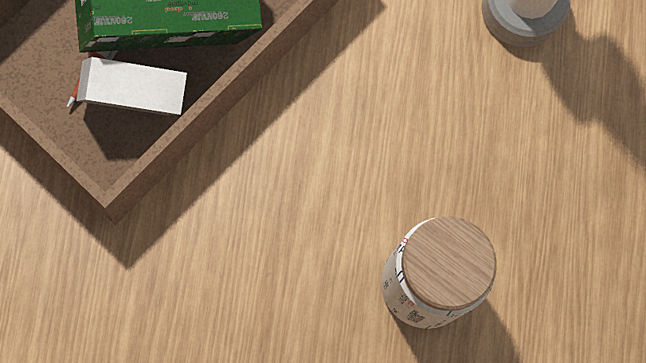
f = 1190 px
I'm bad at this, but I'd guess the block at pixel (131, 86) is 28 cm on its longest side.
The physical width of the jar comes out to 6.8 cm.
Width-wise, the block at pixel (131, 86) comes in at 3.4 cm.
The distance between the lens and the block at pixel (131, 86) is 93.4 cm.
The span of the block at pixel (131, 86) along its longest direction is 8.3 cm.
